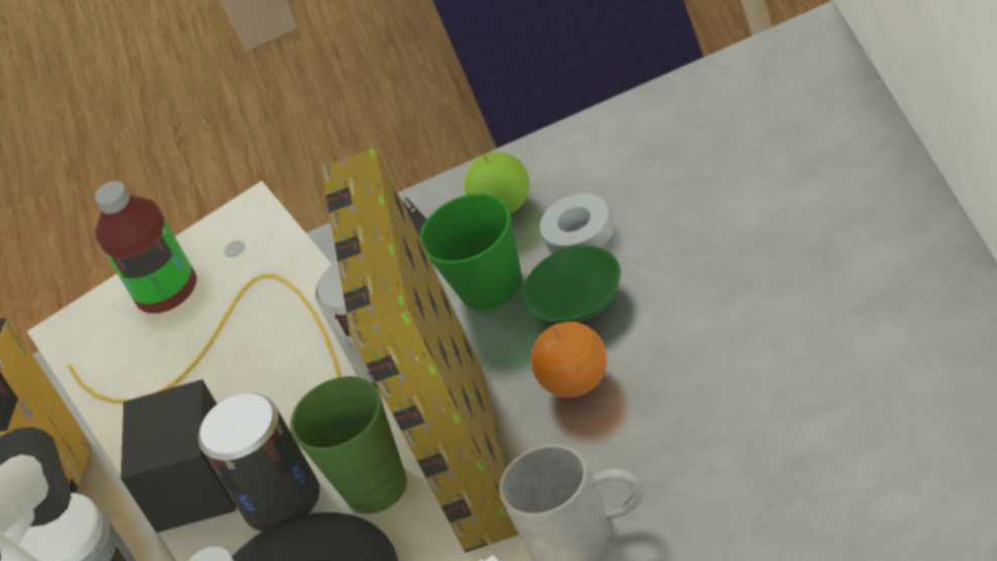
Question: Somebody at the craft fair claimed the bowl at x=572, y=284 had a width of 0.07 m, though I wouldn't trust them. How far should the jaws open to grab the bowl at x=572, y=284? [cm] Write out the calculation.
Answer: Depth: about 236.3 cm
Edge pixels: (528, 307), (618, 262)
Size in pixels = sqrt((618 - 528)^2 + (307 - 262)^2) = 101 px
Focal length: about 2650 px
True size = depth * size in pixels / focal length = 236.3 * 101 / 2650 = 9.0 cm
